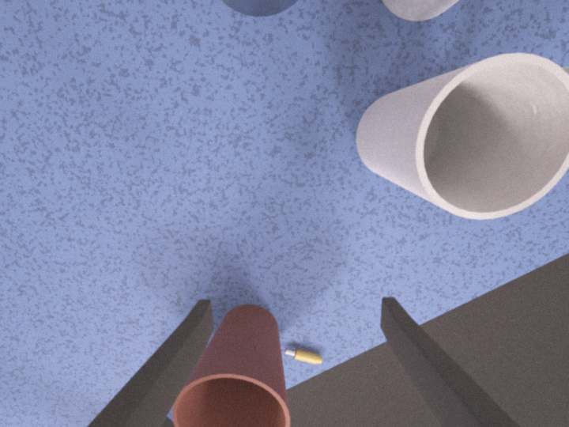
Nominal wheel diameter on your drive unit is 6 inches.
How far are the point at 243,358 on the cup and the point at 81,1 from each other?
Roughly 11 inches.
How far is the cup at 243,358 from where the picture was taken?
Roughly 7.7 inches.
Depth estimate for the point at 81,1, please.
Roughly 7.8 inches.
